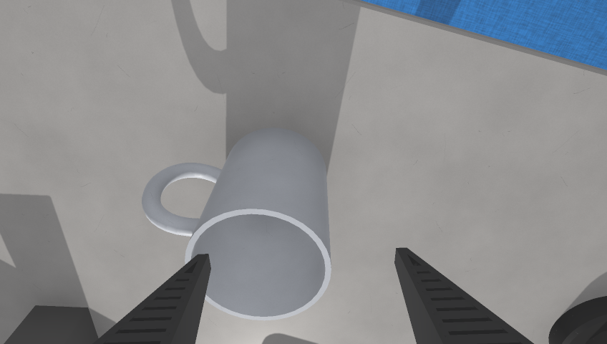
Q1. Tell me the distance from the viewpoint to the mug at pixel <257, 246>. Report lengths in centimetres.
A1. 26.3 centimetres

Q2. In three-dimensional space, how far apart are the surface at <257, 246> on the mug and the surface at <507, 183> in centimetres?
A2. 18.8 centimetres

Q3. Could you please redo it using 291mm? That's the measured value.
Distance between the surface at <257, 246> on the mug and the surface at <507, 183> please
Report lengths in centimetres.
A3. 29.1 centimetres

